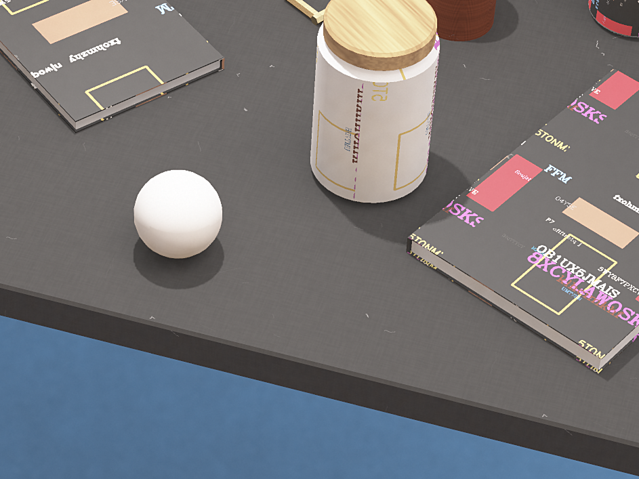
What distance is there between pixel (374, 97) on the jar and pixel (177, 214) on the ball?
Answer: approximately 0.14 metres
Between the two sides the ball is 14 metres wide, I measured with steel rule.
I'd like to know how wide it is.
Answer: It looks closer to 0.05 metres, so I'd double-check that 14 metres.
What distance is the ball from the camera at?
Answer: approximately 1.54 metres
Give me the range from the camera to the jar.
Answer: approximately 1.55 metres
